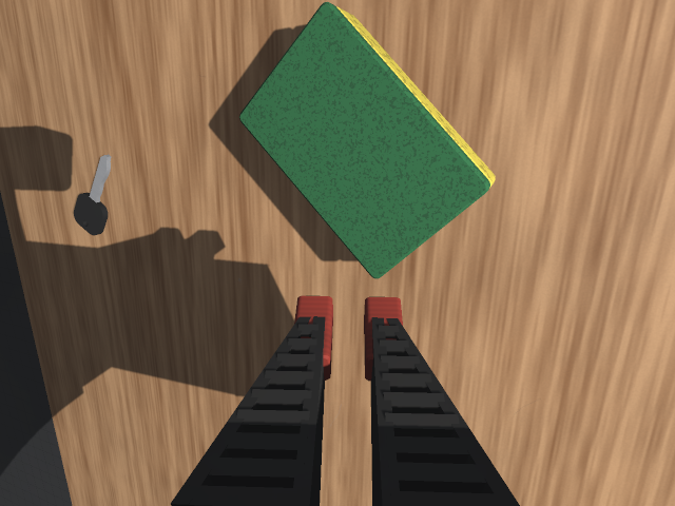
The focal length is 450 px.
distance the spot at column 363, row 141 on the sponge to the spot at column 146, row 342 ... 19.6 cm.
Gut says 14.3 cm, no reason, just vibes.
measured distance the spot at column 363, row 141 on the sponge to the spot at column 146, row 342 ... 19.6 cm.
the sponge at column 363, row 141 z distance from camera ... 15.9 cm.
